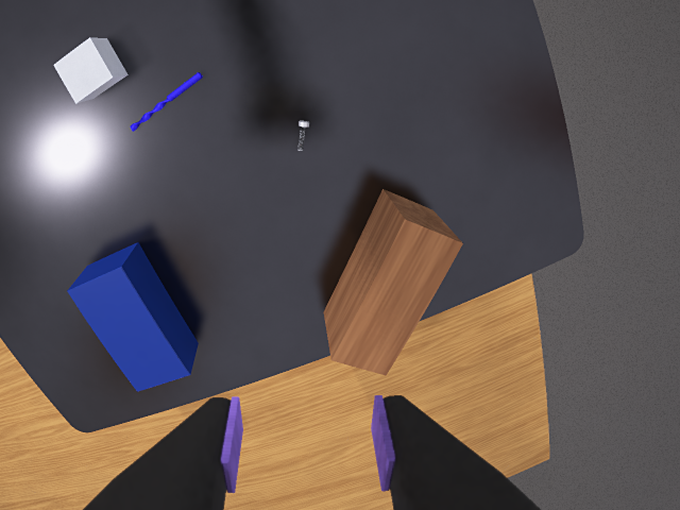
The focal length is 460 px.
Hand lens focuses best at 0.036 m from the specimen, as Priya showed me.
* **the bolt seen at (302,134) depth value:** 0.314 m
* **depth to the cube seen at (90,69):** 0.25 m
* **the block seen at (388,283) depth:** 0.301 m
